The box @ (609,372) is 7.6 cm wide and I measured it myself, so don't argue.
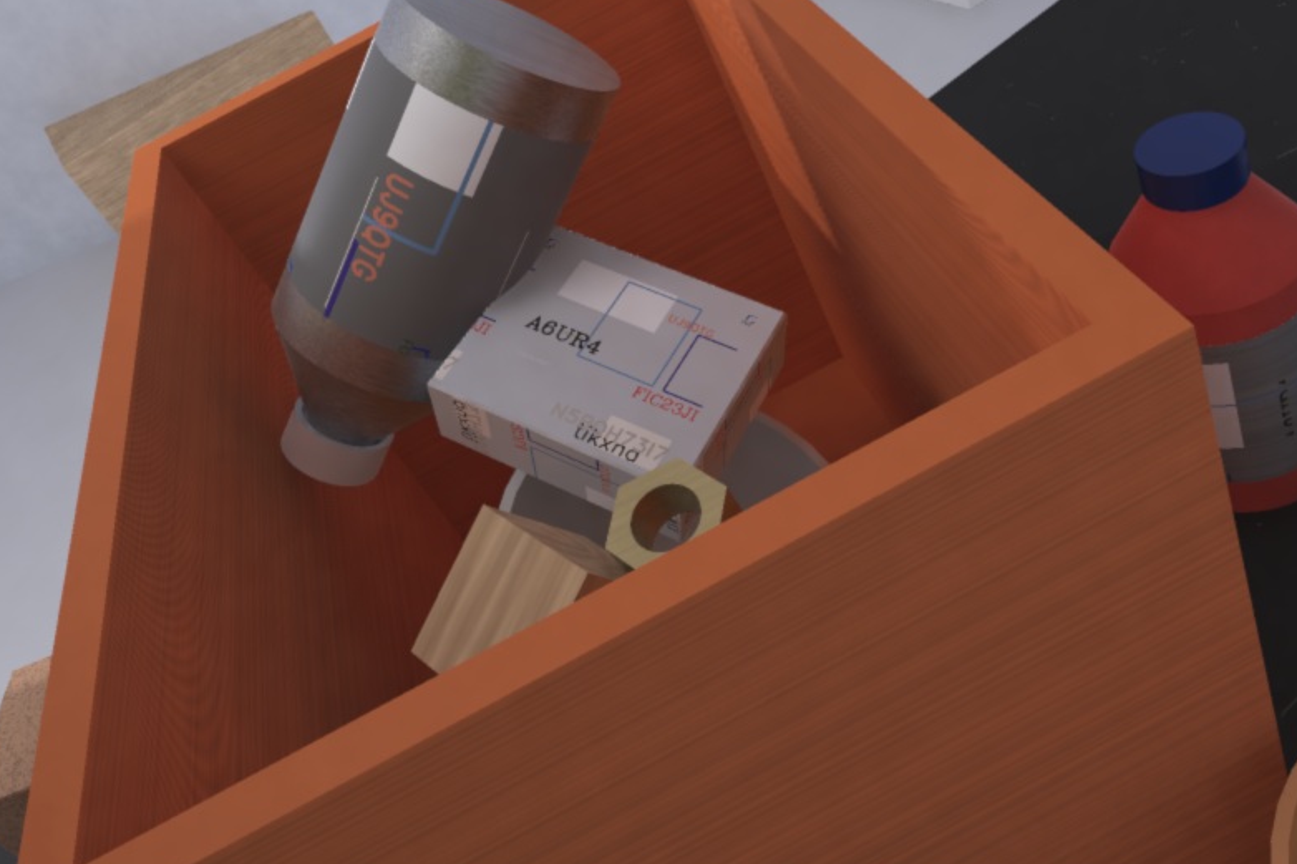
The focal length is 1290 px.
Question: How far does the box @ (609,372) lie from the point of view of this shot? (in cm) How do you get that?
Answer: True size ≈ 7.6 cm, as given
Opposite edges: (482, 315), (744, 432)
Size in pixels = √((744 - 482)² + (432 - 315)²) = 287 px
Distance = focal length · true size / size in pixels = 1290 · 7.6 / 287 = 34.2 cm
